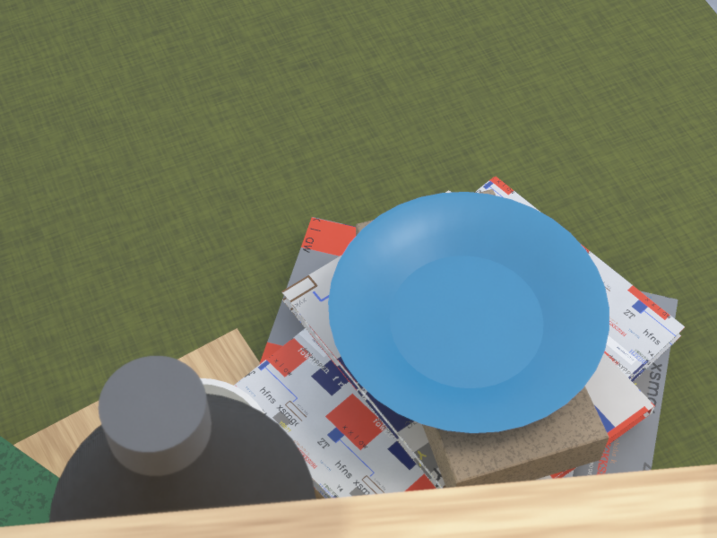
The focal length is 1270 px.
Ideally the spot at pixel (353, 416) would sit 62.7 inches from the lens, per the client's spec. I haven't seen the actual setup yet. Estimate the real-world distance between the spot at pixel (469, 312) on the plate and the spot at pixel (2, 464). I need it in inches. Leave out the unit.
9.9
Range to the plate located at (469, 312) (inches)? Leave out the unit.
25.7
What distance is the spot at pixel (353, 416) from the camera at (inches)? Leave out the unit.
26.2
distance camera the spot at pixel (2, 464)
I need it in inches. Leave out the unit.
25.7
